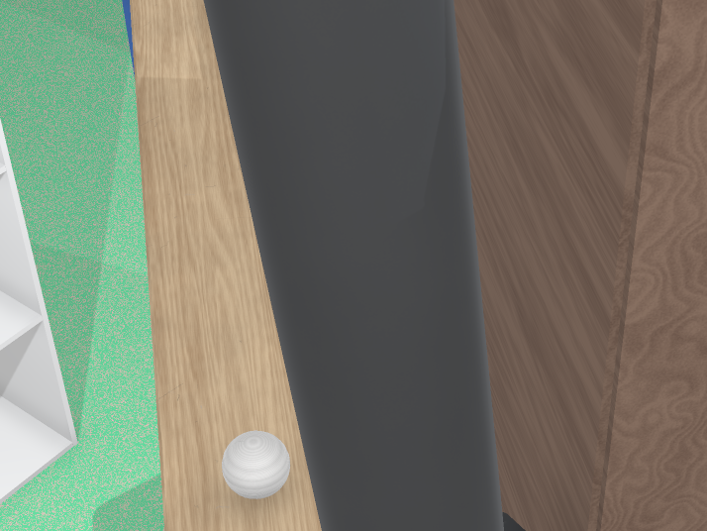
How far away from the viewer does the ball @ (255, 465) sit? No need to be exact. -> Around 84 cm.
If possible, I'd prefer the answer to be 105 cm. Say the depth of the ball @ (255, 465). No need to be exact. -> Around 84 cm.
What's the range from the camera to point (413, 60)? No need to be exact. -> Around 36 cm.
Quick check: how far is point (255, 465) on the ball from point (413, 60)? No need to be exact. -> Around 50 cm.
